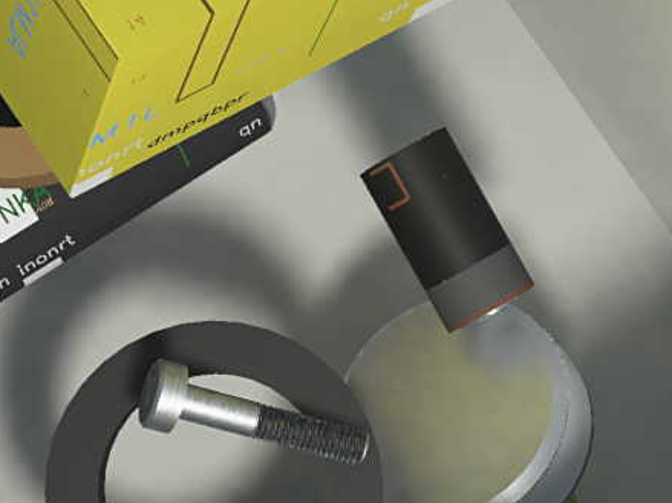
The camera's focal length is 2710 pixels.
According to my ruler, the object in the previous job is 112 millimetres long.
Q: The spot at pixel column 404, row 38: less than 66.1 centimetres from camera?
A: nope
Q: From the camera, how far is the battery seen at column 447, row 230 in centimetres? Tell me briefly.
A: About 88.8 centimetres.
